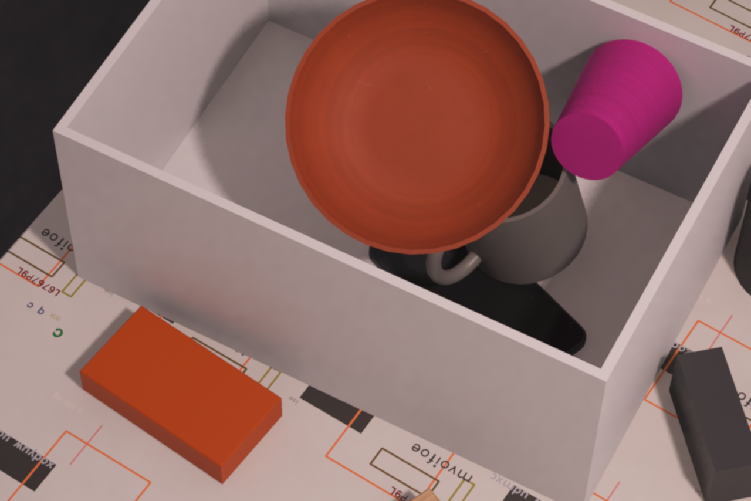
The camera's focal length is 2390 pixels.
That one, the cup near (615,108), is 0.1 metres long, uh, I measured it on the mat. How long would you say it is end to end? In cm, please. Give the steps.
Actual size ≈ 10.0 cm (given)
So the length is 10.0 cm.
